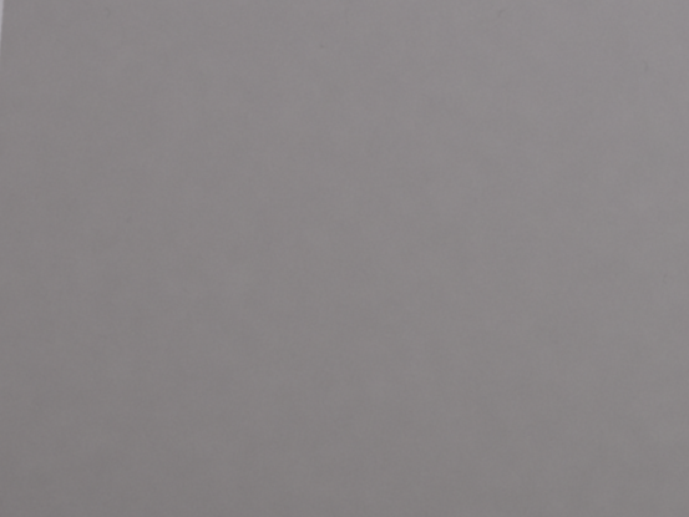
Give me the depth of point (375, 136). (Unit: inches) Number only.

19

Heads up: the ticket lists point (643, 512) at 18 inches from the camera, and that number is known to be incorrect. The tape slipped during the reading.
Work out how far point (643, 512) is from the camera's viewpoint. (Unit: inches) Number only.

19

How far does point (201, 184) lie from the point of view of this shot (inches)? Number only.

19

